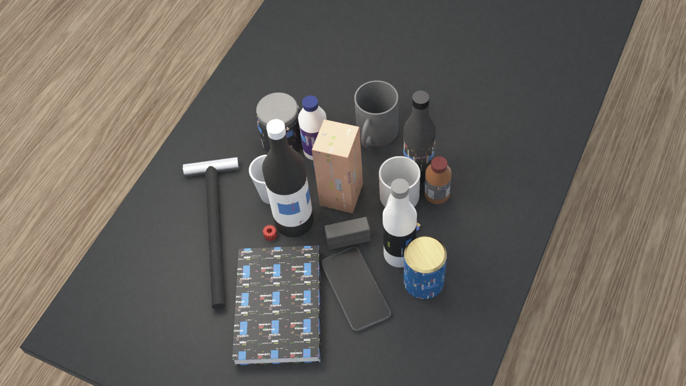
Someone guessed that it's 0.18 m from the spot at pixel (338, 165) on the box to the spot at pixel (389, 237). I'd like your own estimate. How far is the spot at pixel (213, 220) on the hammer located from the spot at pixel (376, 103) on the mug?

Approx. 0.41 m.

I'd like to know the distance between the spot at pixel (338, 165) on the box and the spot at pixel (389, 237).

Approx. 0.16 m.

